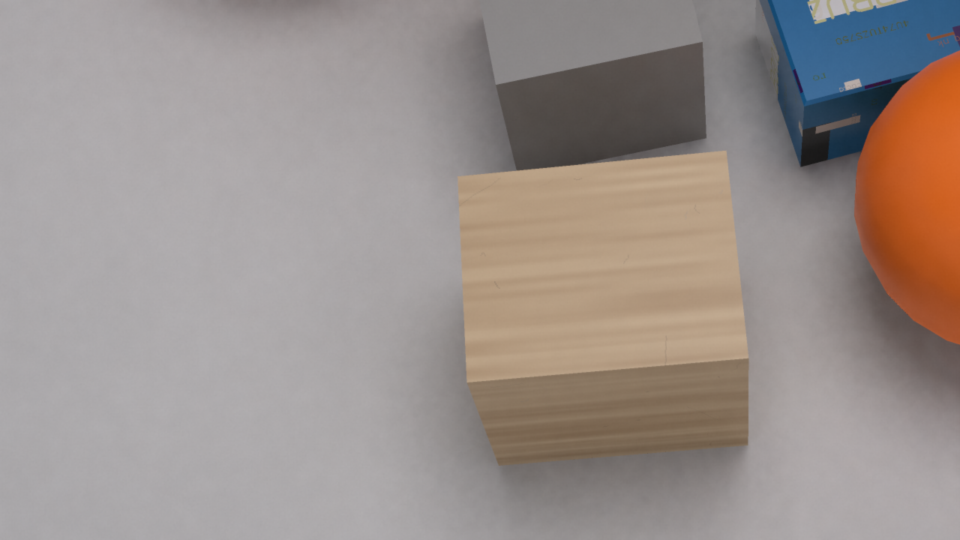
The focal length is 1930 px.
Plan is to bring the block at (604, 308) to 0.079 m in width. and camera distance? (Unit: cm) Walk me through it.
Actual size ≈ 5.8 cm
Edges: (464, 323), (742, 297)
Size in pixels = √((742 - 464)² + (323 - 297)²) = 279 px
Depth = focal length × actual size / size in pixels = 1930 × 5.8 / 279 = 40.1 cm
